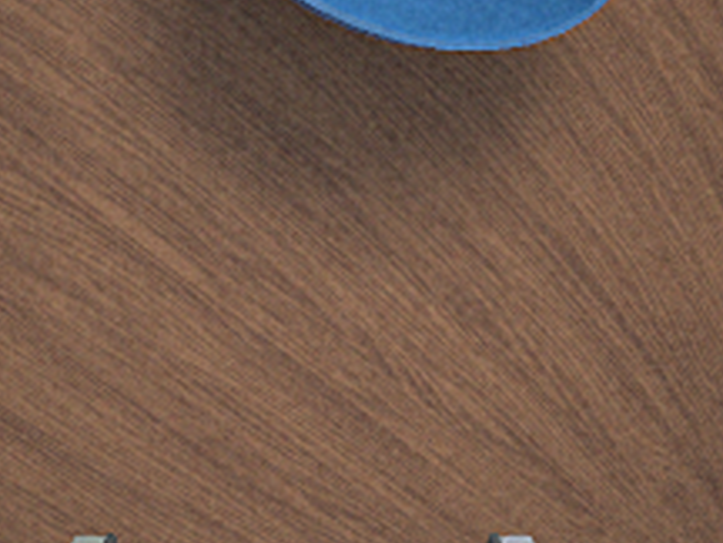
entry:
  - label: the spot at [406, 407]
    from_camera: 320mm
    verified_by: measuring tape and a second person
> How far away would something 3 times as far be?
960mm
